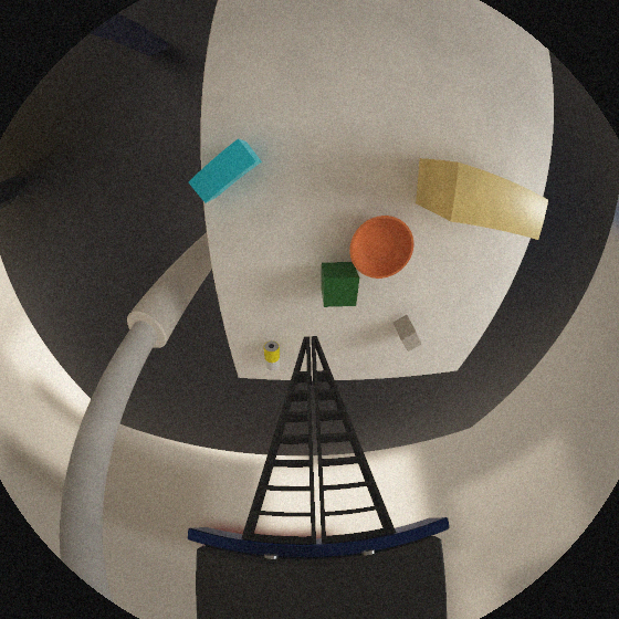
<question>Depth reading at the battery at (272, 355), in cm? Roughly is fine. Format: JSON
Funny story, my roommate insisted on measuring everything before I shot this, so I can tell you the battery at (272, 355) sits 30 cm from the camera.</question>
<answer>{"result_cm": 30}</answer>
